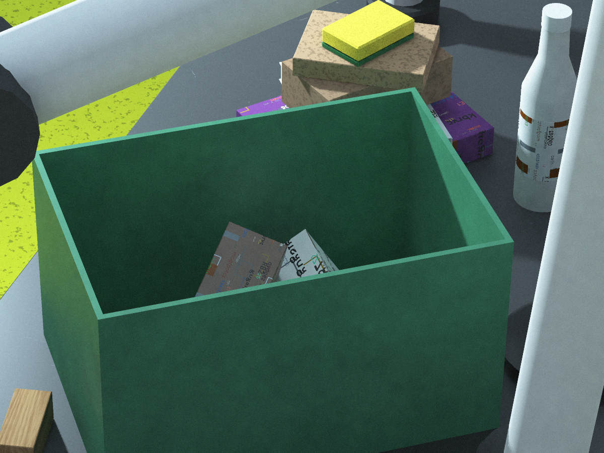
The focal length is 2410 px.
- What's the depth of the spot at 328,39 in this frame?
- Around 2.54 metres
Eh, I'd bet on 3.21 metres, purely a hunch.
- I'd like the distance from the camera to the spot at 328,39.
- Around 2.54 metres
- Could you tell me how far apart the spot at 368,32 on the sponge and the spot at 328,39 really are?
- Around 0.04 metres
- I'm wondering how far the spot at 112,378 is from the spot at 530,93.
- Around 0.62 metres
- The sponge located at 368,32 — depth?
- Around 2.53 metres
